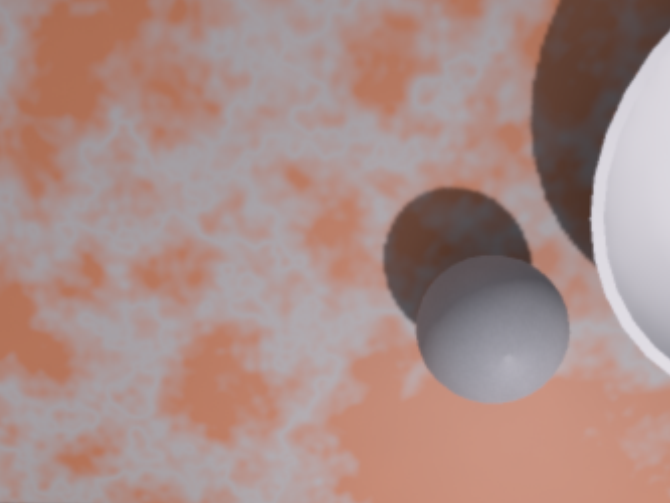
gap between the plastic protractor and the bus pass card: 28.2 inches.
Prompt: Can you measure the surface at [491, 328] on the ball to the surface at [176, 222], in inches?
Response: 3.6 inches.

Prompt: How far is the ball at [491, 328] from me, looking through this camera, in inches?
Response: 8.6 inches.

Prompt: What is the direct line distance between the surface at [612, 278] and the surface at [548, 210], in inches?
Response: 1.3 inches.

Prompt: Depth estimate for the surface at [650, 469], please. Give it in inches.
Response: 10.8 inches.

